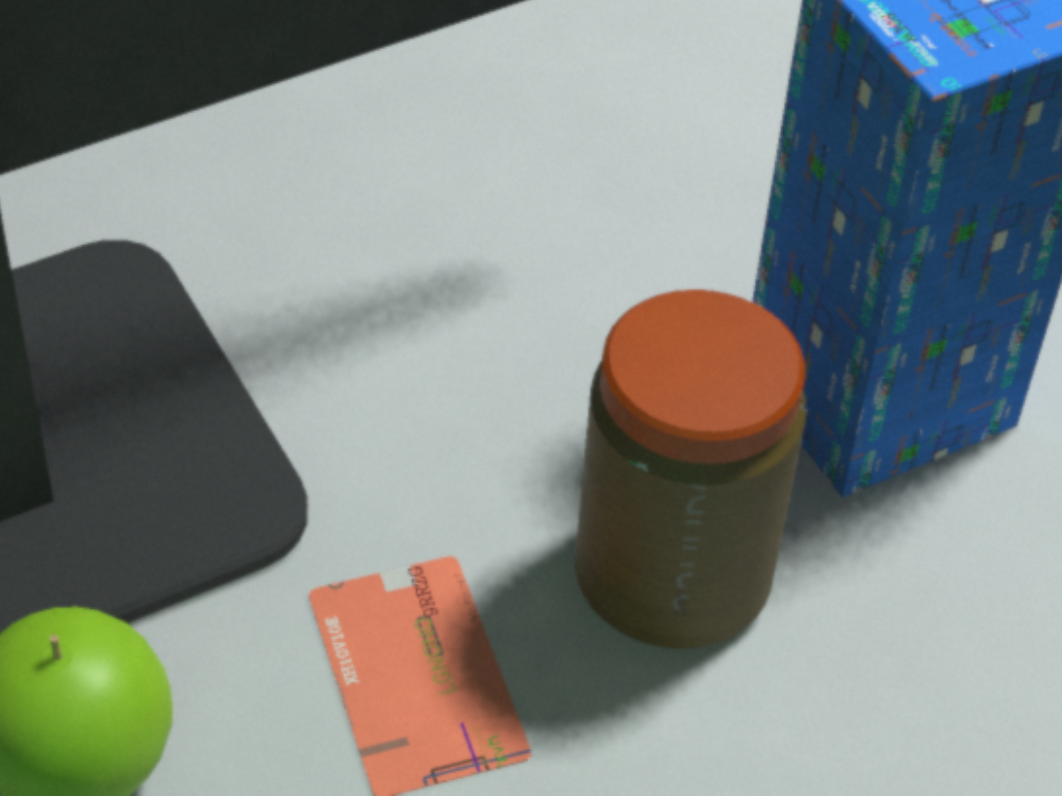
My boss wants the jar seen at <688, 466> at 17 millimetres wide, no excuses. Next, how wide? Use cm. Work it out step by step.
Distance from the camera ≈ 72.8 cm
Endpoints: (585, 459), (792, 478)
Size in pixels = sqrt((792 - 585)^2 + (478 - 459)^2) = 208 px
Focal length ≈ 2290 px
True size = distance from the camera * size in pixels / focal length = 72.8 * 208 / 2290 = 6.6 cm
